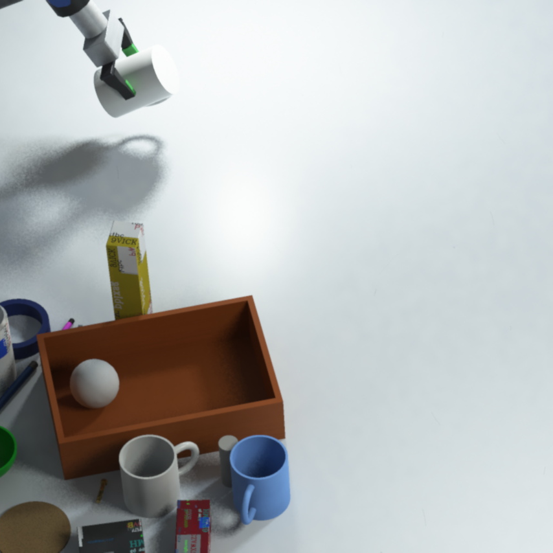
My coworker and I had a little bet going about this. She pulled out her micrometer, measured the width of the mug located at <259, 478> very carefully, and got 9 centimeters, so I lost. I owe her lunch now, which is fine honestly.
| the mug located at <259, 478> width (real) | 9 centimeters |
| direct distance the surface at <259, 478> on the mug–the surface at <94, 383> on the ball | 36 centimeters |
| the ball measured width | 8 centimeters |
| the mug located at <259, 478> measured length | 14 centimeters |
